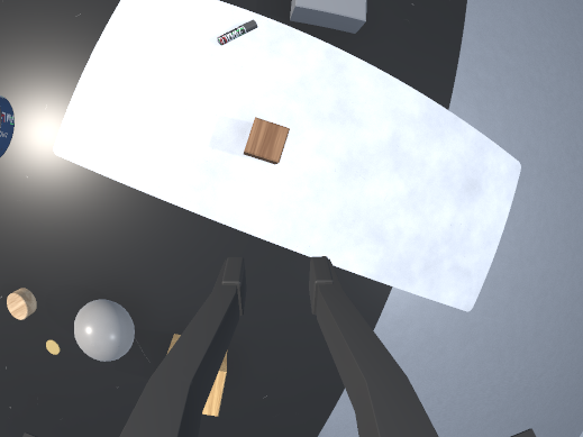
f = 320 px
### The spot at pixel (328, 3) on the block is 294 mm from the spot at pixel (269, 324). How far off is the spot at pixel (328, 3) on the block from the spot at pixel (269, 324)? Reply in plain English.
Taking depth into account, the spot at pixel (328, 3) on the block and the spot at pixel (269, 324) are 294 mm apart.

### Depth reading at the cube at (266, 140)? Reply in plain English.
The distance between the lens and the cube at (266, 140) is 243 mm.

